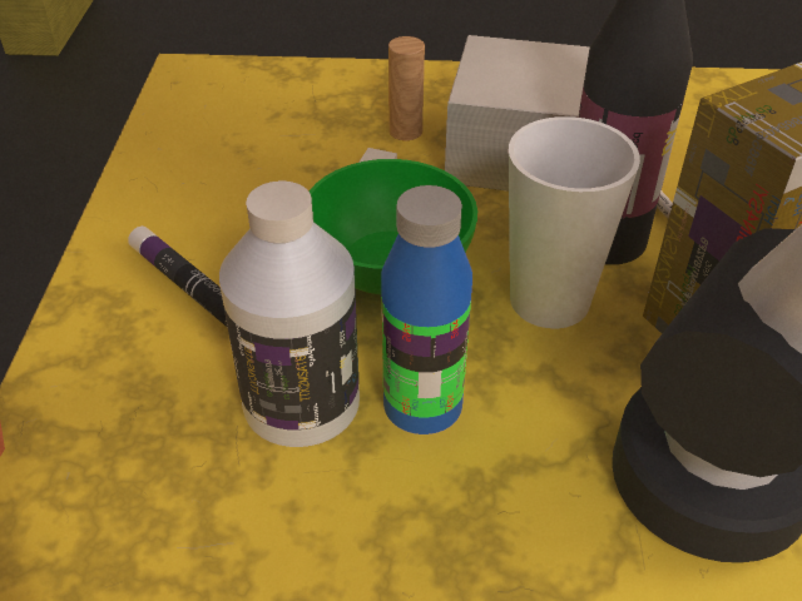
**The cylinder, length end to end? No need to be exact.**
about 8 cm

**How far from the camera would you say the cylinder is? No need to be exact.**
about 68 cm

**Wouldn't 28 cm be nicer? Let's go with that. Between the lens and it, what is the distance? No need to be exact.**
about 68 cm

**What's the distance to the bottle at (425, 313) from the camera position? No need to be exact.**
about 44 cm

